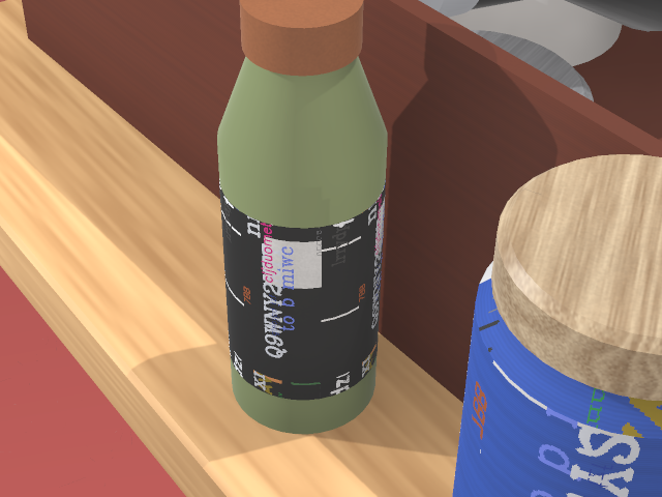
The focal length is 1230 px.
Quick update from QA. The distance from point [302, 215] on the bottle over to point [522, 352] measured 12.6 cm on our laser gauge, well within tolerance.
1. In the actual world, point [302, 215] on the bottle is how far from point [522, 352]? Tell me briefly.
12.6 cm, going by the figure you gave.
